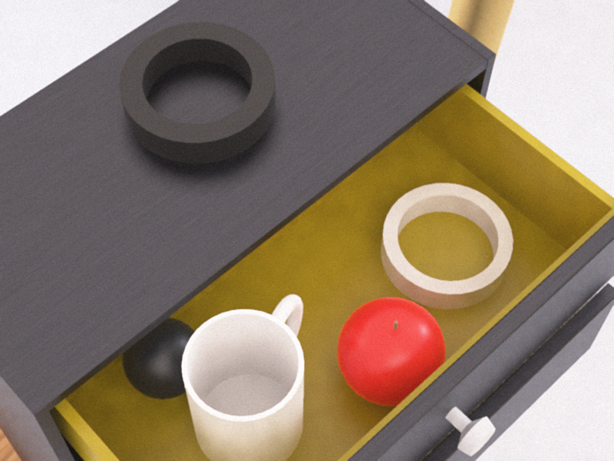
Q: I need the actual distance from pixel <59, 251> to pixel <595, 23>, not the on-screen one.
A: approx. 205.4 cm
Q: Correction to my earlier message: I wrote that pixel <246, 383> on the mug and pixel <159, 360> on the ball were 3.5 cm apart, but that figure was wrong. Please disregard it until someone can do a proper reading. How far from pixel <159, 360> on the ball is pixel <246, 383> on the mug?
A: approx. 7.5 cm
